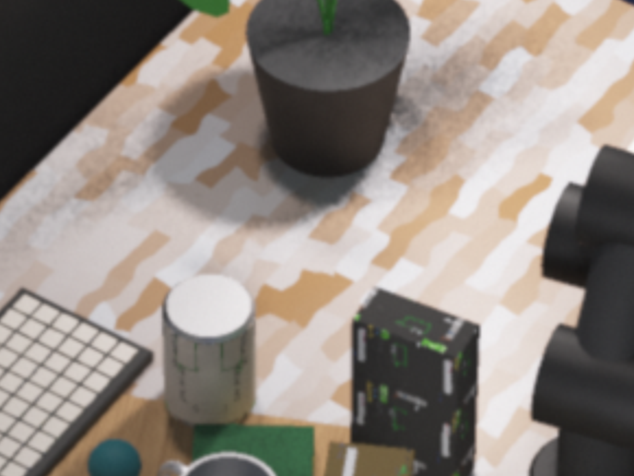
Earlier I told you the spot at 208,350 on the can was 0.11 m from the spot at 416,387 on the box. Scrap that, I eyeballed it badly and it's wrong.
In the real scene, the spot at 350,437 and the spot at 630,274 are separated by 0.29 m, point to point.
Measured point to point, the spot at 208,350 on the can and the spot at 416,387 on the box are 0.17 m apart.
